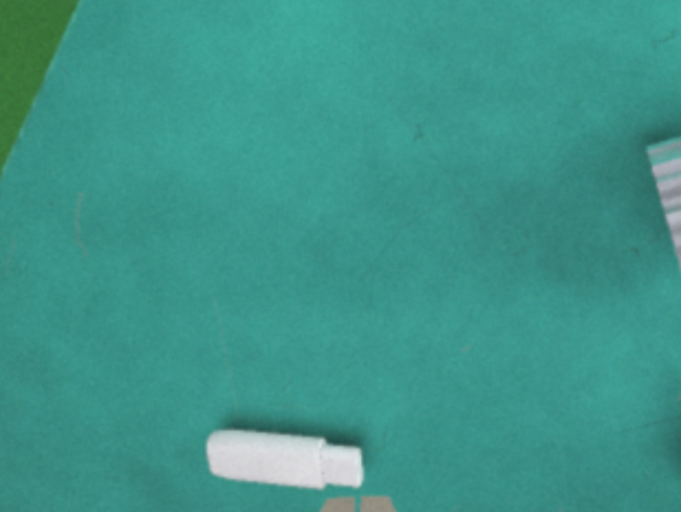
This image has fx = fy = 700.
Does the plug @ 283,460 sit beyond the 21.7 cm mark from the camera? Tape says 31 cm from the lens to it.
yes
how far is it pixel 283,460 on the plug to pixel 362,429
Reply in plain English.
The distance from pixel 283,460 on the plug to pixel 362,429 is 3.6 cm.
